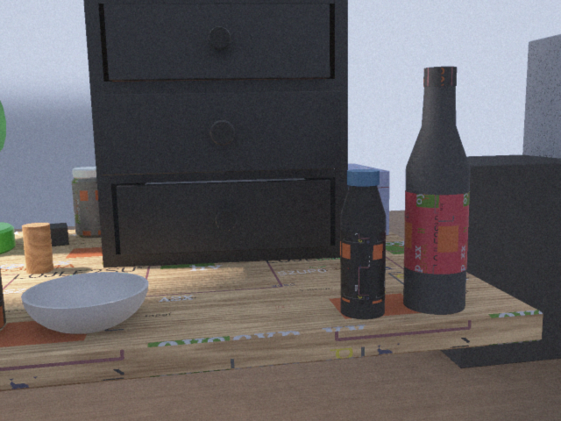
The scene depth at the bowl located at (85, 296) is 55.1 centimetres.
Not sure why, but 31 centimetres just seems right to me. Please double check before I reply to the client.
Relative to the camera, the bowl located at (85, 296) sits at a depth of 55.1 centimetres.
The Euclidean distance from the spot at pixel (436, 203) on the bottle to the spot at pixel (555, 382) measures 174.8 centimetres.
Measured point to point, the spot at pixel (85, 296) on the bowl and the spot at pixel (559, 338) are 203.5 centimetres apart.
